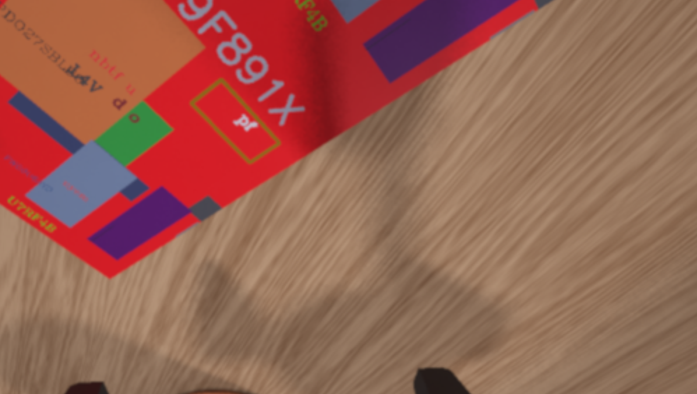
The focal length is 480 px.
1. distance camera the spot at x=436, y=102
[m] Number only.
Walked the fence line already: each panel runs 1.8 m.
0.161
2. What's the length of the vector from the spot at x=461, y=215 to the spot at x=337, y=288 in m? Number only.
0.061
